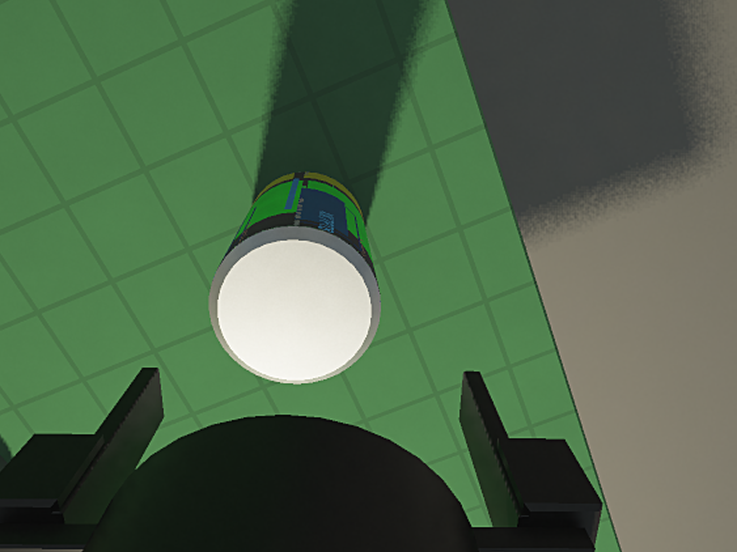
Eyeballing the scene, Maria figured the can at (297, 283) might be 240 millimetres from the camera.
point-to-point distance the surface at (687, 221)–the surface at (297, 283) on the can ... 1011 millimetres.
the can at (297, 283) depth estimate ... 210 millimetres.
